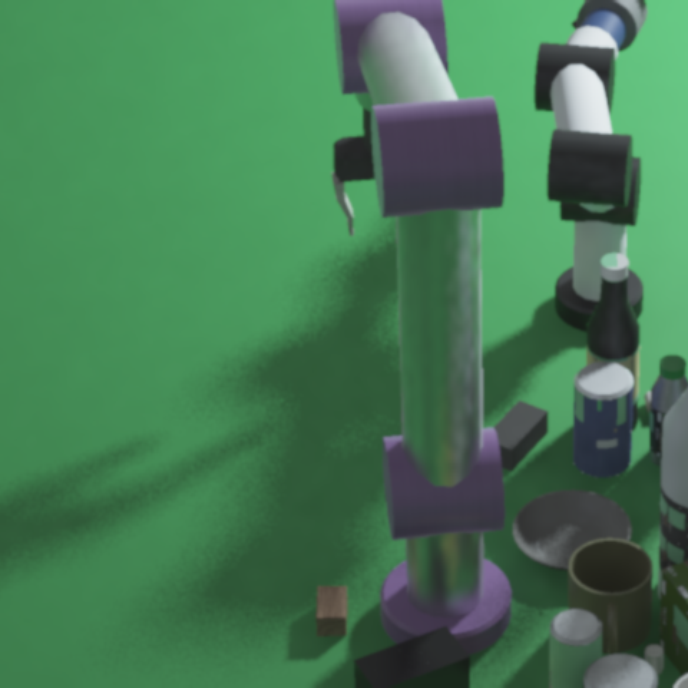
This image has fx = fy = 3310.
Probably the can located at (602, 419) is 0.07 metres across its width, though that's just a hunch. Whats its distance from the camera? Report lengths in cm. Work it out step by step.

Real size ≈ 6.4 cm
Opposite edges: (574, 419), (631, 419)
Size in pixels = 631 − 574 = 57 px
Depth = focal length × real size / size in pixels = 3310 × 6.4 / 57 = 371.6 cm
